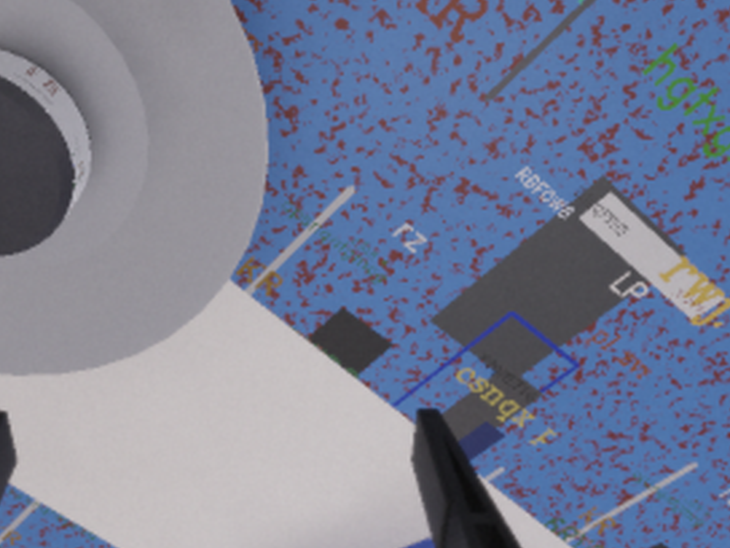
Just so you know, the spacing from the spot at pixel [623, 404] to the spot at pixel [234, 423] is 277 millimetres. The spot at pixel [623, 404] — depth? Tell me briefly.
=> The camera is 514 millimetres from the spot at pixel [623, 404].
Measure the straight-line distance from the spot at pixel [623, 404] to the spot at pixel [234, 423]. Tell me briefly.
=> According to the information above, 277 millimetres.
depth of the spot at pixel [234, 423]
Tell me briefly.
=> Depth: 496 millimetres.
